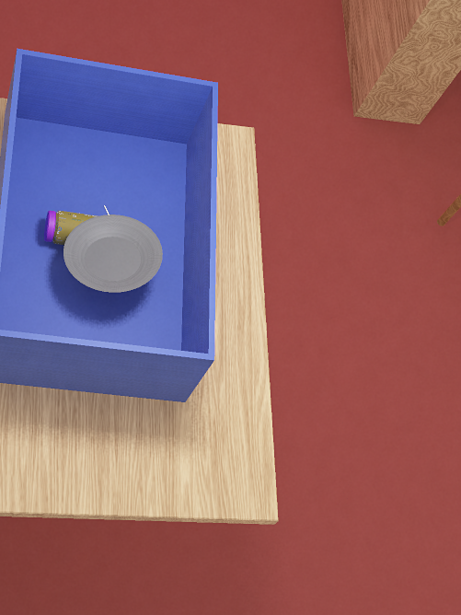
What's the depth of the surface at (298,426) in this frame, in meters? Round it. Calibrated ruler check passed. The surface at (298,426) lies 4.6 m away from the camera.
4.6 m from the camera.

